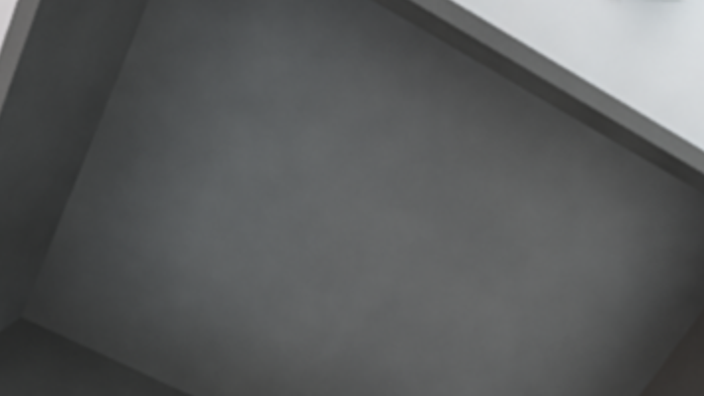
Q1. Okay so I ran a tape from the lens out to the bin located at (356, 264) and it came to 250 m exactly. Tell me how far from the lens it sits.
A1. It looks closer to 250 millimeters, so I'd double-check that 250 m.

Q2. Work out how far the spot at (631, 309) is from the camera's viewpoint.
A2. Roughly 248 millimeters

